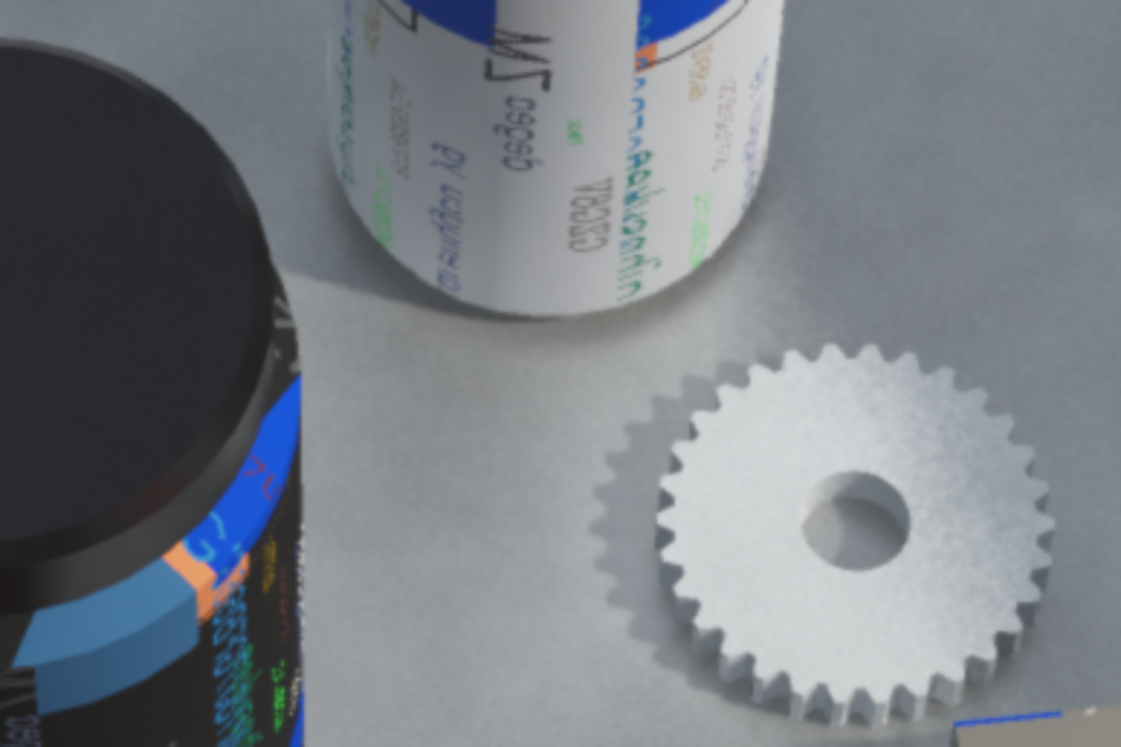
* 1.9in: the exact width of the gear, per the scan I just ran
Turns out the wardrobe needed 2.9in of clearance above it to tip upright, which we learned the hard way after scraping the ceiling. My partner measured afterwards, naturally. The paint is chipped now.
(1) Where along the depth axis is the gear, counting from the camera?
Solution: Depth: 35.4in.
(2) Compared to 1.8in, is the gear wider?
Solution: yes
